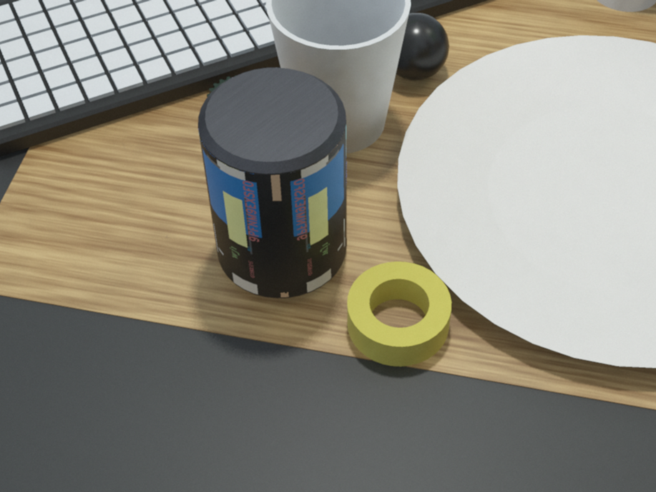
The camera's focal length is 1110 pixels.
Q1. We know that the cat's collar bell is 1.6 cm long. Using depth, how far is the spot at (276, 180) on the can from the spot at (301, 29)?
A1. roughly 17 cm

